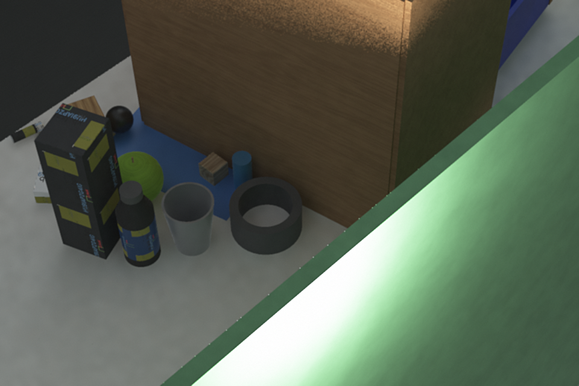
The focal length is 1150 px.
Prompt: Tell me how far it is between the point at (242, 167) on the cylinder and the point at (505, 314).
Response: 43 cm

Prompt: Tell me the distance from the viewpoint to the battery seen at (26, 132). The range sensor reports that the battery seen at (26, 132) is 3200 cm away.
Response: That 3200 cm doesn't fit this picture. I'd estimate 174 cm.

